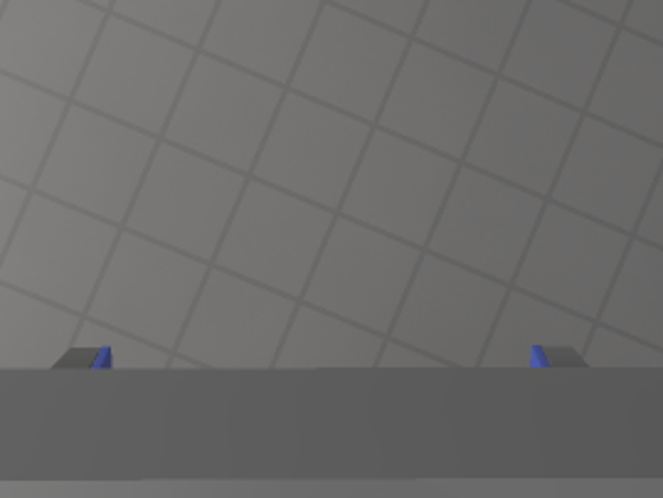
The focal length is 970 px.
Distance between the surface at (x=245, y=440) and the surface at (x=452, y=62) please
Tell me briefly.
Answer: Around 14.8 centimeters, point to point.
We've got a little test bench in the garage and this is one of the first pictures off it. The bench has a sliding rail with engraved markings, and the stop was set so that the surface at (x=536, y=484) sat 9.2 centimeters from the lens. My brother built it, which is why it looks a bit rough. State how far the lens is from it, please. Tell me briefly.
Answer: That's given as 9.2 centimeters.
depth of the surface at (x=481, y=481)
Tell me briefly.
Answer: The depth is 9.2 centimeters.
